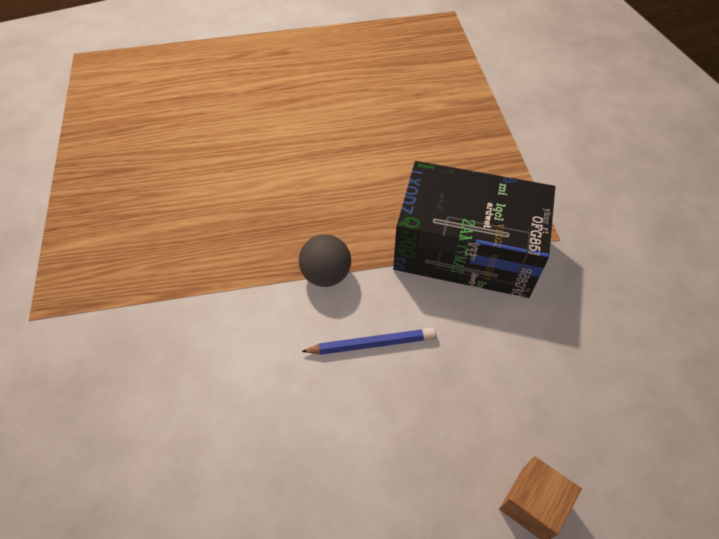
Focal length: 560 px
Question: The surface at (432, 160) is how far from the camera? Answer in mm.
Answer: 545mm

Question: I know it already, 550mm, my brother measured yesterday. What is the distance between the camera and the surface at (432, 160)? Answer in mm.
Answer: 550mm

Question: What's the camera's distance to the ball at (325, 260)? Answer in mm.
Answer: 438mm

